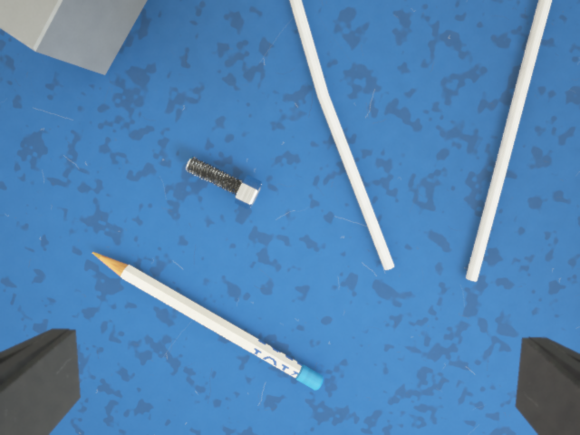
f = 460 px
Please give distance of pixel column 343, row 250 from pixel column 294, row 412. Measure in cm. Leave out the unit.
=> 8.7
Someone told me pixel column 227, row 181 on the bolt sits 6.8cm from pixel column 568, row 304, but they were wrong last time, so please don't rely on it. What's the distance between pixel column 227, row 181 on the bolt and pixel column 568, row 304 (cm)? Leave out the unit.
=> 16.8
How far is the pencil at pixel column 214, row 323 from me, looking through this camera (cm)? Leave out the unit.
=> 21.9
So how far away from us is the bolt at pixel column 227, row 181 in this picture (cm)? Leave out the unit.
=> 20.6
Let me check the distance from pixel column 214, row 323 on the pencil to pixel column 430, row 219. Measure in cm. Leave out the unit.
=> 11.2
